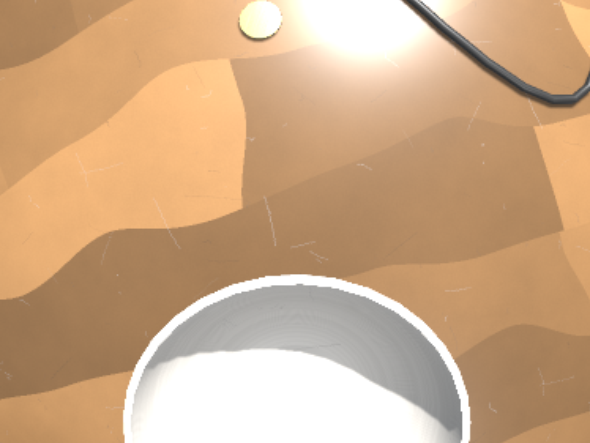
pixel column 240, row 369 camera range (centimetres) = 20.1
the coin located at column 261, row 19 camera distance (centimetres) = 19.3
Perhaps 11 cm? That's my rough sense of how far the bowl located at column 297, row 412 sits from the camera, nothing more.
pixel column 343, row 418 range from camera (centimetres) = 20.3
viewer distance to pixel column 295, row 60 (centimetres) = 19.6
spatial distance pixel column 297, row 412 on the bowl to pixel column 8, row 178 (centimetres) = 18
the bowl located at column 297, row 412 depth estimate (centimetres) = 20.3
